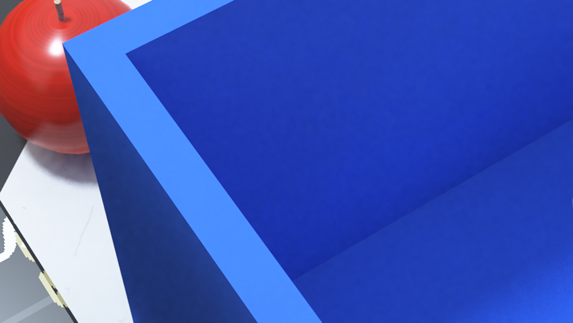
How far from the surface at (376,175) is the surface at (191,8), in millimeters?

Approximately 140mm.

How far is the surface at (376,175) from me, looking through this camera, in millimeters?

Approximately 443mm.

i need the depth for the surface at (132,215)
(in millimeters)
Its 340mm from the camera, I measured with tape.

340mm.

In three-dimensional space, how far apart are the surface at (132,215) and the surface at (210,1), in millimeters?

Approximately 63mm.

